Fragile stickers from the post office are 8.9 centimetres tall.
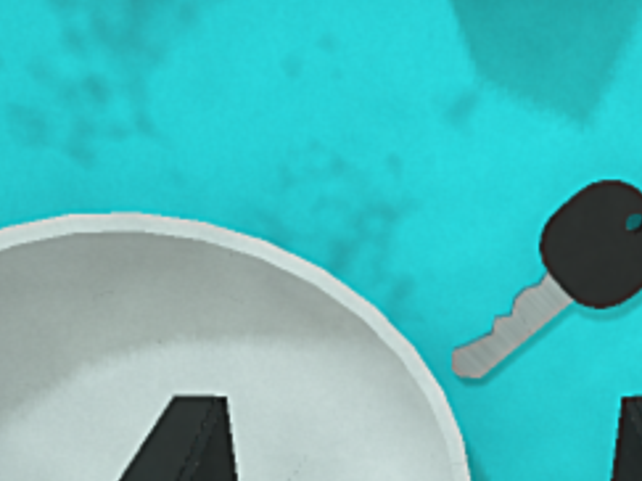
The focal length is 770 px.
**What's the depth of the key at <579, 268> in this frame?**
14.7 centimetres

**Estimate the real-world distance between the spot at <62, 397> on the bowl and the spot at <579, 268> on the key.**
10.7 centimetres

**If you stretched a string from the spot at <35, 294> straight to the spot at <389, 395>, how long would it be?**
6.7 centimetres

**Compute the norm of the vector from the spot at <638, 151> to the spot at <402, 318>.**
5.6 centimetres

